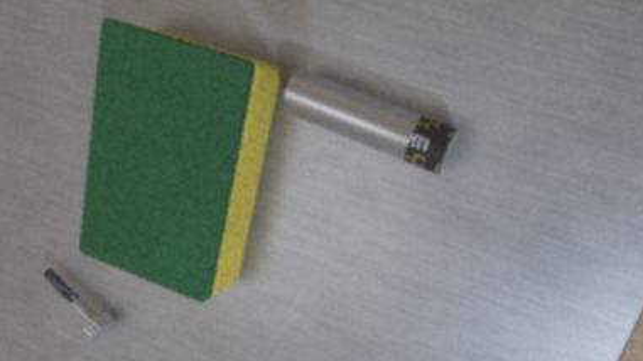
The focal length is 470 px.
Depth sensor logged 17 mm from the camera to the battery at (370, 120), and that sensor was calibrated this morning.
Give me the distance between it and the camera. Roughly 17.2 cm. The 17 mm figure must have the wrong number or unit.
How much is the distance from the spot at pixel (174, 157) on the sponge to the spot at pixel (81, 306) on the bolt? 11.2 cm
